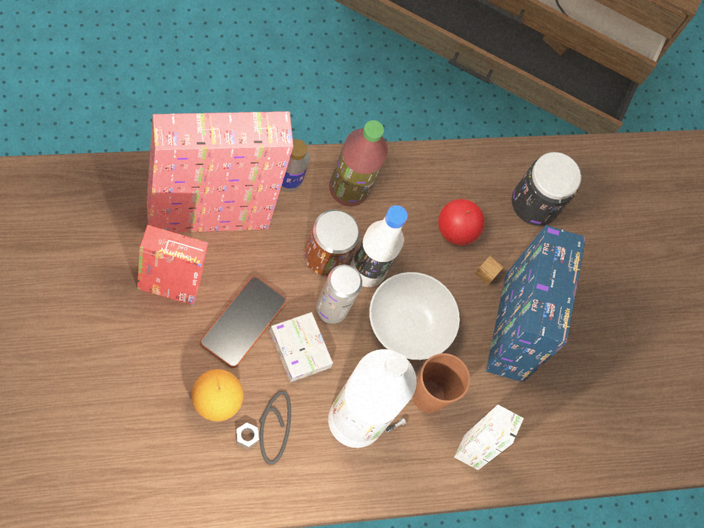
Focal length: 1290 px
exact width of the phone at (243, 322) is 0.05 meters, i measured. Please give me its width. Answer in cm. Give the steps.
Actual size ≈ 5.0 cm (your figure)
So the width is 5.0 cm.
